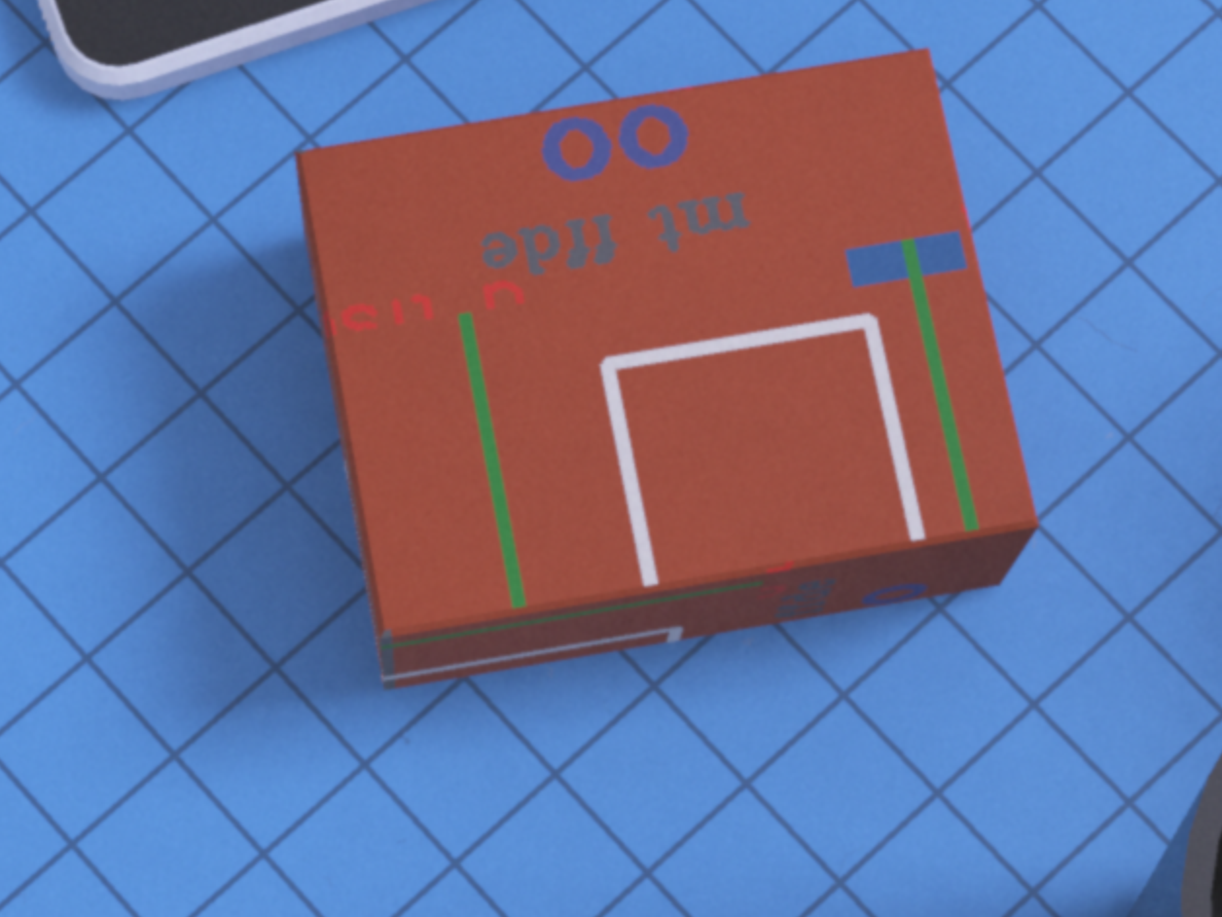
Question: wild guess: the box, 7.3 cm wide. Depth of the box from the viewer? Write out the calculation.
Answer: True size ≈ 8.6 cm
Opposite edges: (338, 421), (990, 309)
Size in the image = √((990 - 338)² + (421 - 309)²) = 662 px
Focal length ≈ 3080 px
Depth = focal length × true size / size in the image = 3080 × 8.6 / 662 = 40.0 cm
